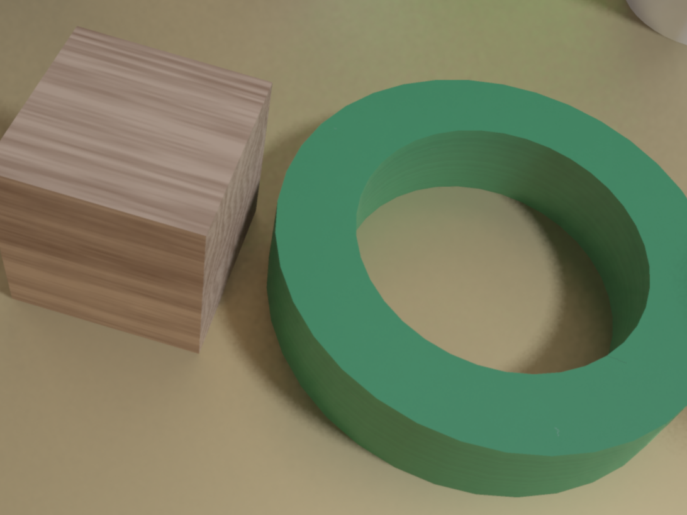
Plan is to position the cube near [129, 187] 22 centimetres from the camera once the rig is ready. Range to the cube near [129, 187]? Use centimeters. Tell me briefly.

Maybe 19 centimetres.

